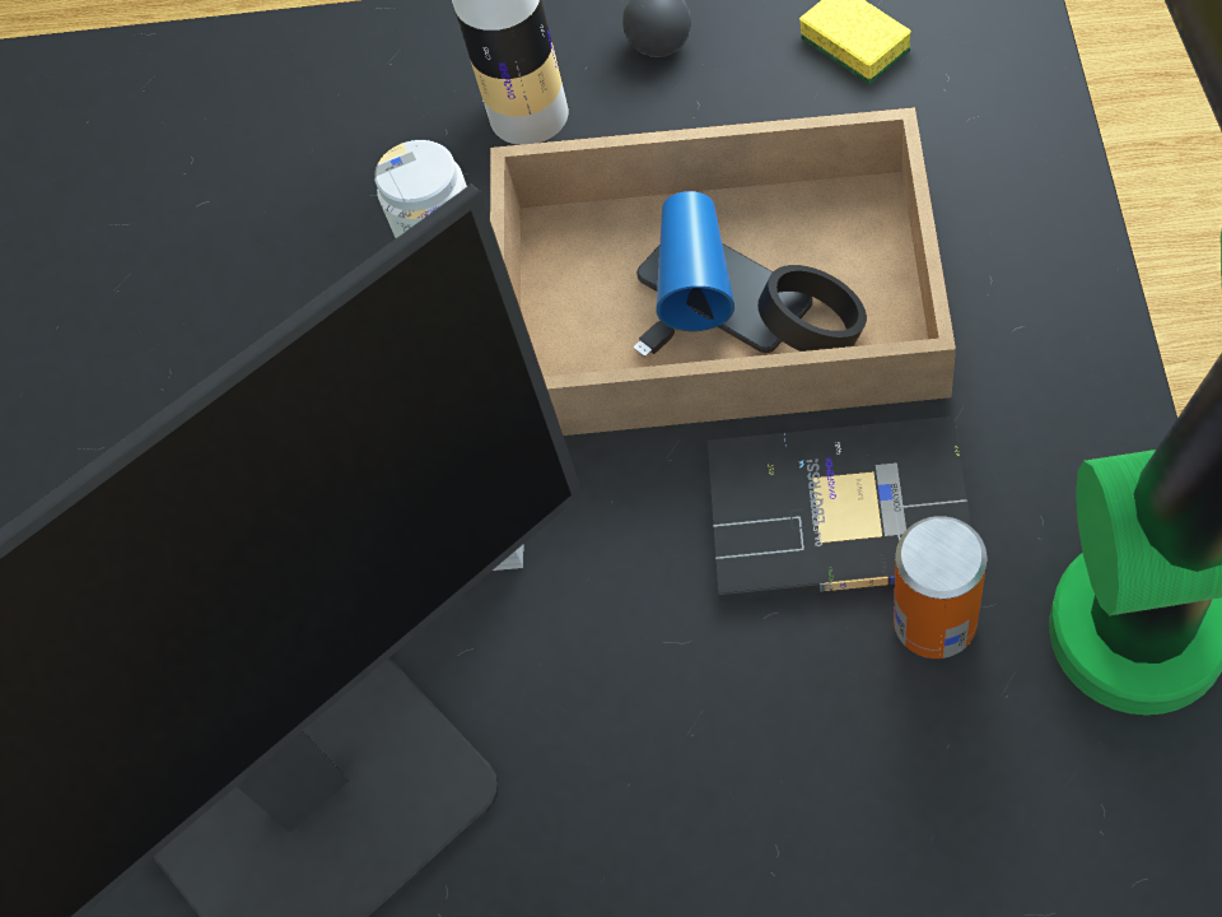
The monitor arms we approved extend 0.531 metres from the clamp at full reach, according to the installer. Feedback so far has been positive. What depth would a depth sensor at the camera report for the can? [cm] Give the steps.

Physical size ≈ 6.2 cm
Endpoints: (895, 585), (982, 588)
Apparent size = sqrt((982 - 895)^2 + (588 - 585)^2) = 87 px
Focal length ≈ 1560 px
Distance = focal length * physical size / apparent size = 1560 * 6.2 / 87 = 111.2 cm
